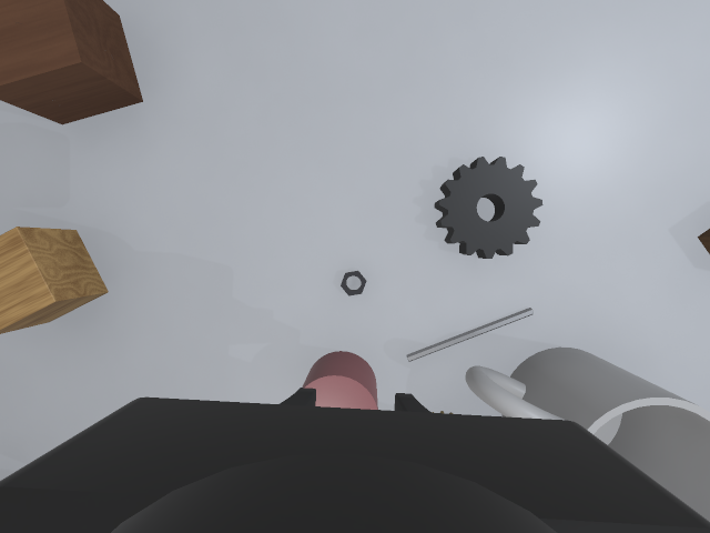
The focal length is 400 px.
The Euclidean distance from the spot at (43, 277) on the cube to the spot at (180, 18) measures 16 cm.
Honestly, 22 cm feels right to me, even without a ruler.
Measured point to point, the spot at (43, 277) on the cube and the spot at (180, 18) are 16 cm apart.
